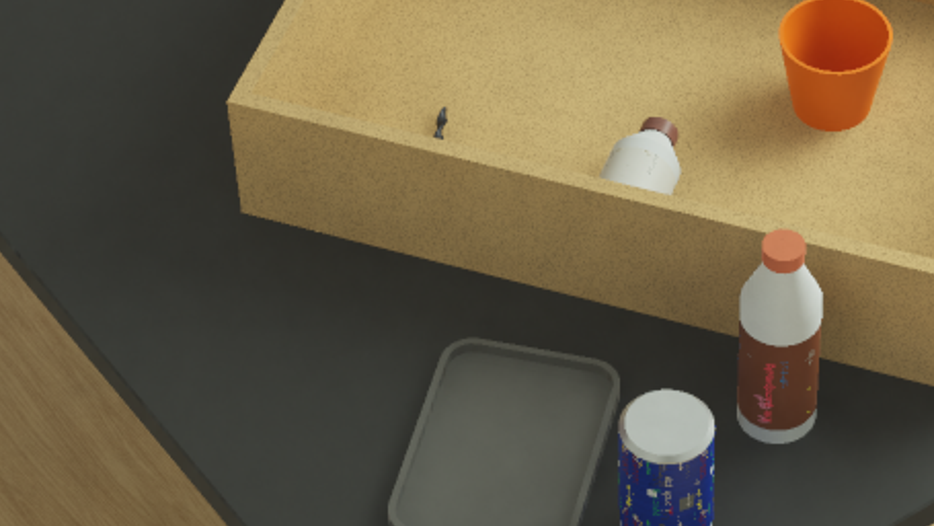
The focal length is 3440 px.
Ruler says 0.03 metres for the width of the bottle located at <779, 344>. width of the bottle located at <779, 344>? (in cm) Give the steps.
Physical size = 3.0 cm (given)
No estimate is needed, so the answer is 3.0 cm.
